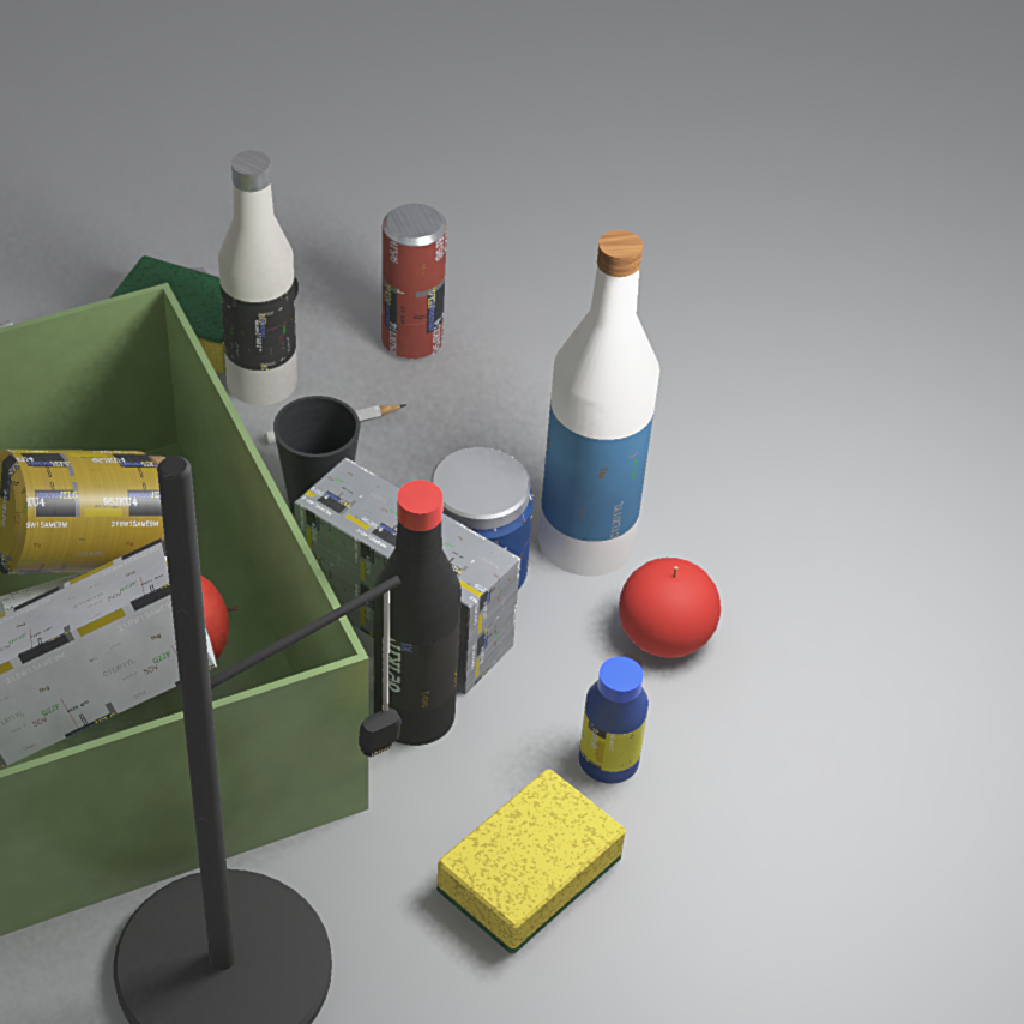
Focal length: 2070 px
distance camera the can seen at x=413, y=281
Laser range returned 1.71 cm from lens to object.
Roughly 1.71 m. The 1.71 cm figure must have the wrong number or unit.
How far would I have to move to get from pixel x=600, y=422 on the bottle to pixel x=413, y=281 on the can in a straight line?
0.28 m
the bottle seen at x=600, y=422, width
0.07 m
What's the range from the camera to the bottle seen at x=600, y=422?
1.49 m
